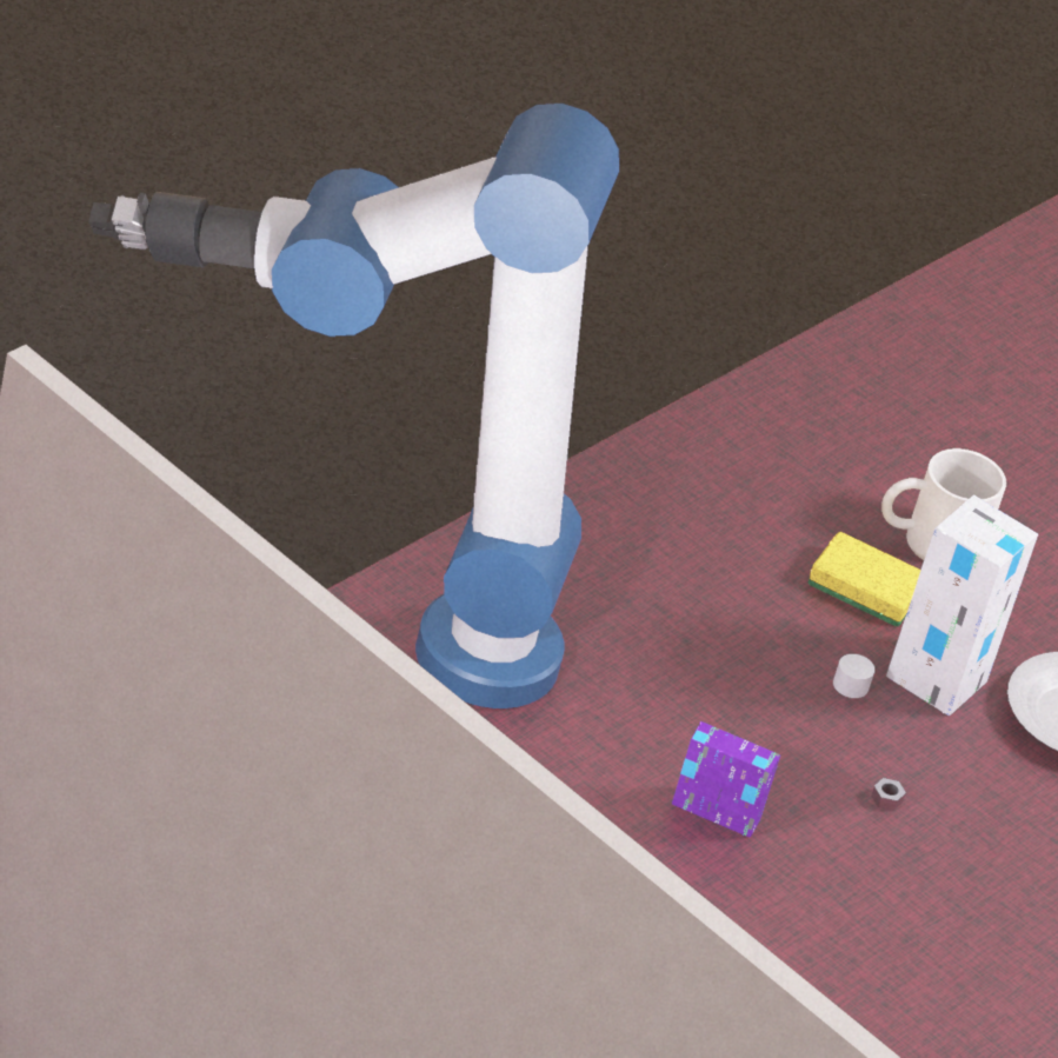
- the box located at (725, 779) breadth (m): 0.08
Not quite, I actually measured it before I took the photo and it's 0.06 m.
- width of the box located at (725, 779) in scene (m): 0.06
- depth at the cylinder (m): 3.54
